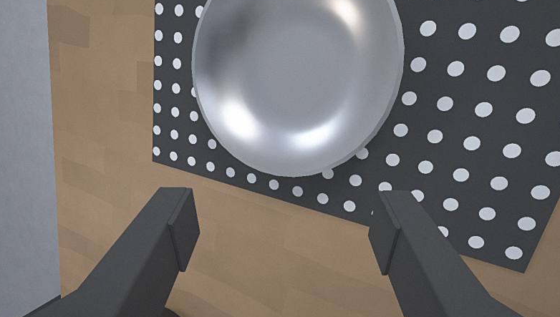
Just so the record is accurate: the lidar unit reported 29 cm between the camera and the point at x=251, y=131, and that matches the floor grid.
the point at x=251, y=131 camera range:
29 cm
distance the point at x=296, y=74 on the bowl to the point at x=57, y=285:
328 cm
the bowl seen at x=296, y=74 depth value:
27.1 cm
